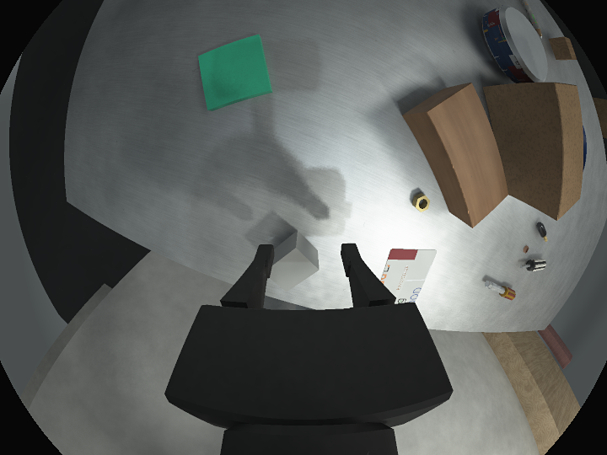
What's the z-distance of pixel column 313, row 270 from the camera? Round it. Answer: Around 15cm
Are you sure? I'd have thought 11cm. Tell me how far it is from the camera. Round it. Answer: Around 15cm
